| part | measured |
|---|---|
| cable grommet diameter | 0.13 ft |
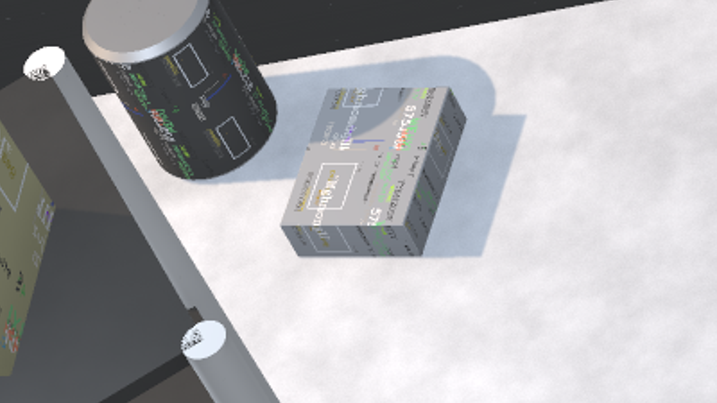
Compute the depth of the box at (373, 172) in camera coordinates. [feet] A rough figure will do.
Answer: 8 ft
